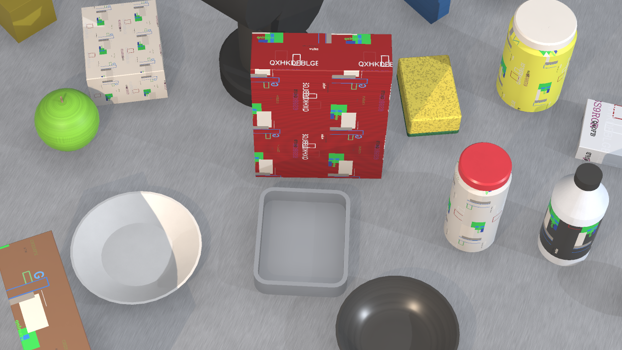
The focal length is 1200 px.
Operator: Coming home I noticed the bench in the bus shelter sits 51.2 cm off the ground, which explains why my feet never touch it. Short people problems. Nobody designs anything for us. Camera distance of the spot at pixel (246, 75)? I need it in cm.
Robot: 158 cm
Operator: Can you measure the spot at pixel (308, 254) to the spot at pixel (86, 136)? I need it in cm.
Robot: 32 cm
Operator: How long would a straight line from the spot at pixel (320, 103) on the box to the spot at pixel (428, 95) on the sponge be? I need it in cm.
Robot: 21 cm
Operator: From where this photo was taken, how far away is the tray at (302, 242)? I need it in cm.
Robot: 147 cm
